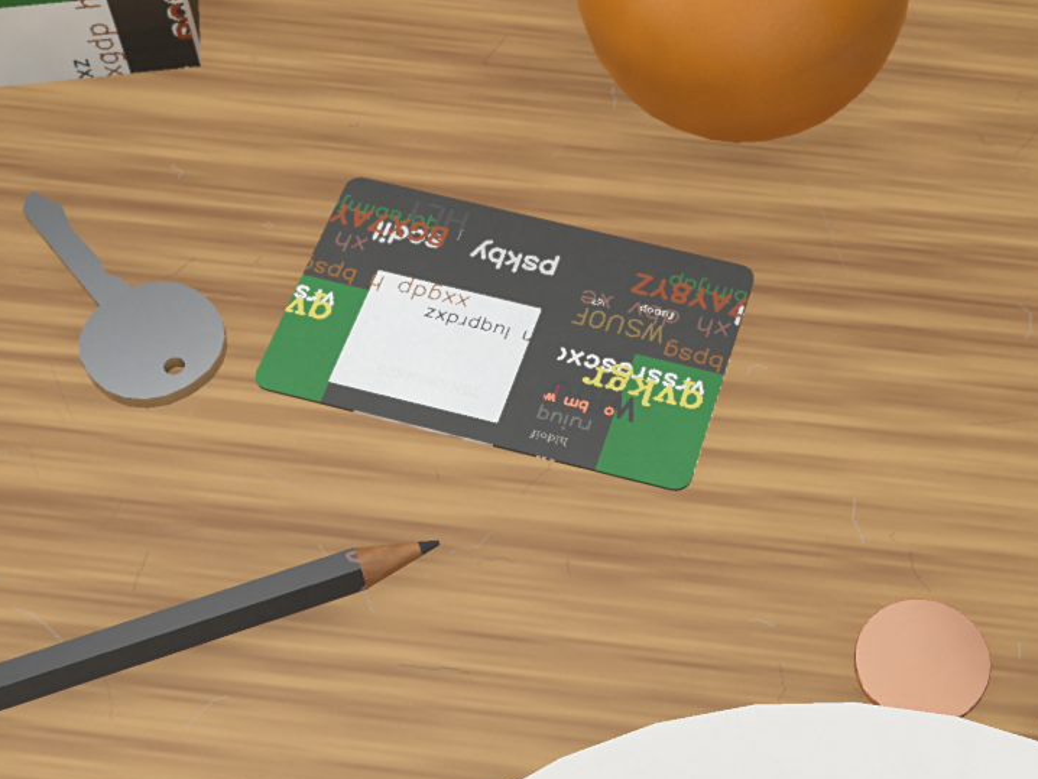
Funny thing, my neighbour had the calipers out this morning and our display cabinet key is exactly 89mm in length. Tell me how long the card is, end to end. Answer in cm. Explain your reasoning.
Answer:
Distance ≈ 35.4 cm
Edges: (301, 277), (722, 381)
Size in pixels = √((722 − 301)² + (381 − 277)²) = 434 px
Focal length ≈ 1820 px
True size = distance × size in pixels ÷ focal length = 35.4 × 434 ÷ 1820 = 8.4 cm
